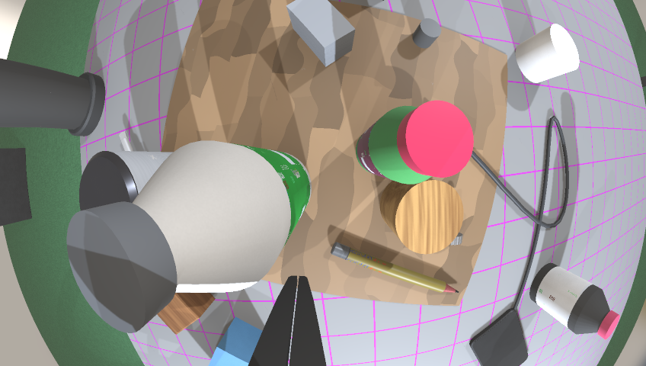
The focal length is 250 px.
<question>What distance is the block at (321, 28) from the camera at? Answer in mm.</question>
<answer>Around 166 millimeters.</answer>
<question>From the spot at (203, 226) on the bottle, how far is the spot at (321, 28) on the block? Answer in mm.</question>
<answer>Around 172 millimeters.</answer>
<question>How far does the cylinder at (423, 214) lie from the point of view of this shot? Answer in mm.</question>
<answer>Around 160 millimeters.</answer>
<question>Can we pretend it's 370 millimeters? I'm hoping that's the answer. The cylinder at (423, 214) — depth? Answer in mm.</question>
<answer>Around 160 millimeters.</answer>
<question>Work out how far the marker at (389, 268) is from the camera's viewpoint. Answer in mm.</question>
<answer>Around 212 millimeters.</answer>
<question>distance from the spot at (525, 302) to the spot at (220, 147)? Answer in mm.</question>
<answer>Around 385 millimeters.</answer>
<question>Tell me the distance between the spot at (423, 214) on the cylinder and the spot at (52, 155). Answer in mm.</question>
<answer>Around 2197 millimeters.</answer>
